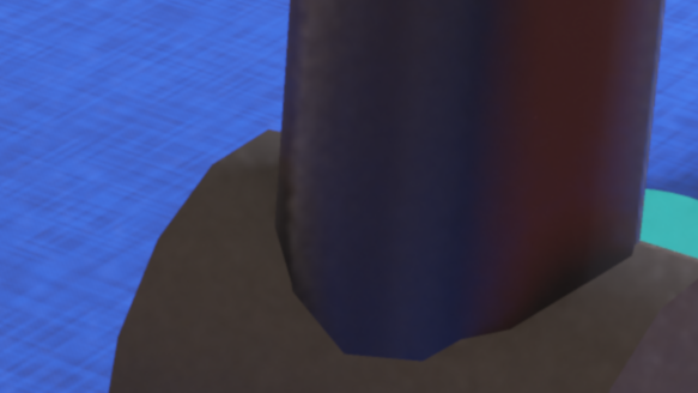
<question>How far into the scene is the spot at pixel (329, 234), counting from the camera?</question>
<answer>745 mm</answer>
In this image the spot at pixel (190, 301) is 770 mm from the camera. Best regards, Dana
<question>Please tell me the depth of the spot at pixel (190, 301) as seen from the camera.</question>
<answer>770 mm</answer>
